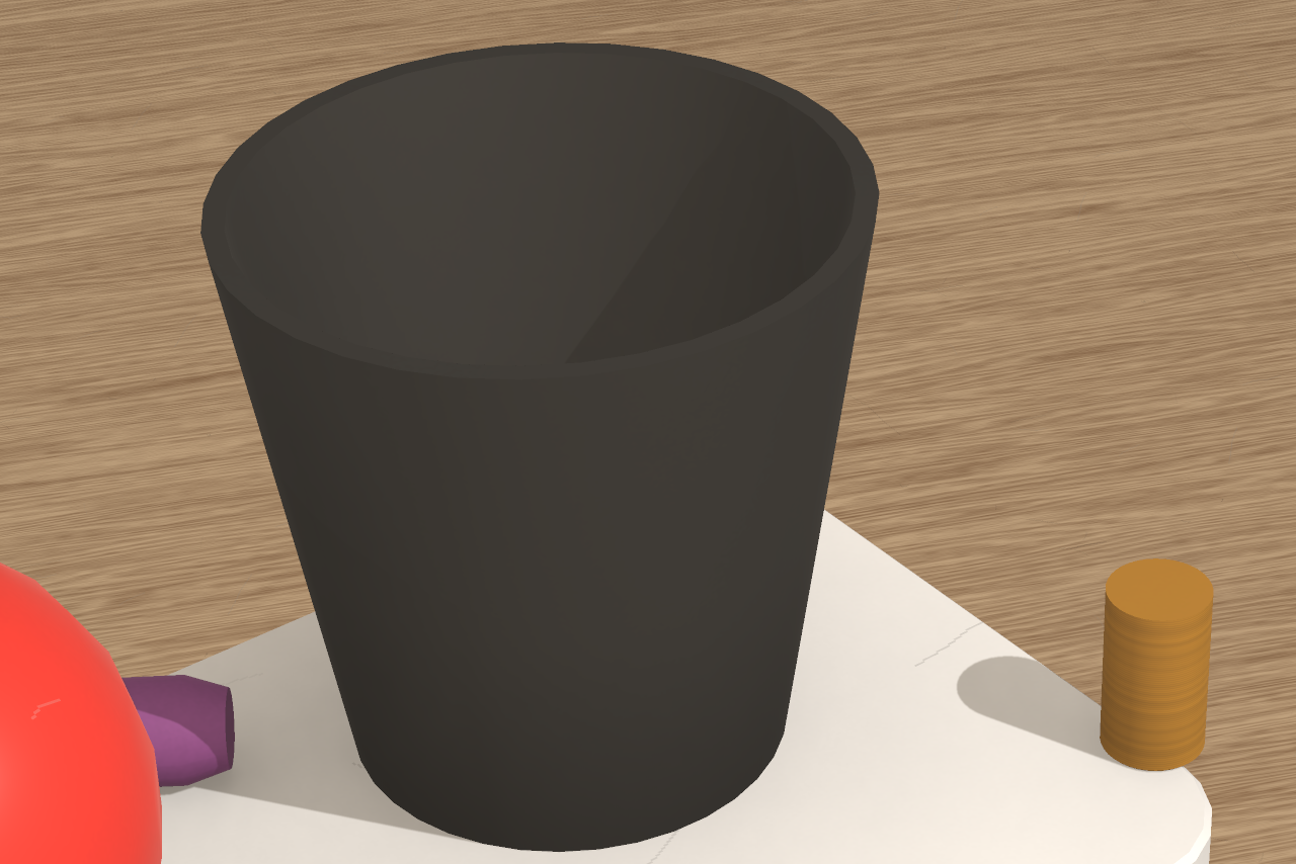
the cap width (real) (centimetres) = 1.4
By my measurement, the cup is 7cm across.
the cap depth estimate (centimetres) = 45.7
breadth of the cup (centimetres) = 7
